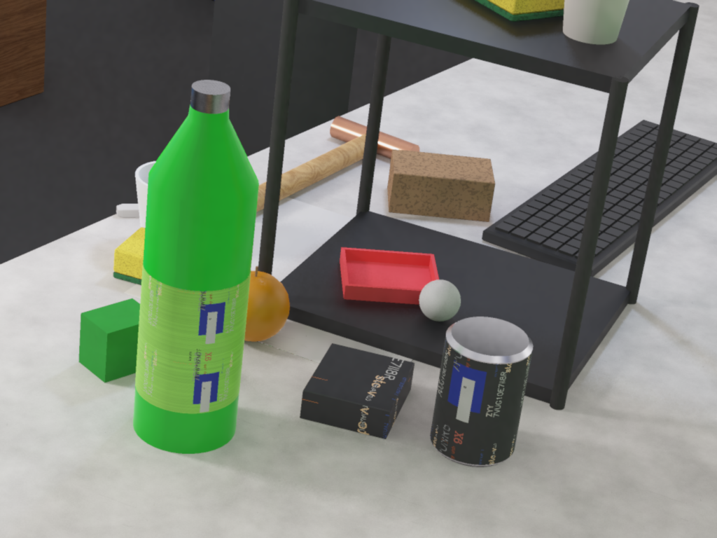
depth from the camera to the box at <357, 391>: 1.51 m.
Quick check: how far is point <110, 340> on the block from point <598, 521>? 0.45 m.
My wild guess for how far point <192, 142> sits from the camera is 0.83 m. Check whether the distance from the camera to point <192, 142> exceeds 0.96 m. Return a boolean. True
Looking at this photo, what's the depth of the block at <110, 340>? 1.52 m.
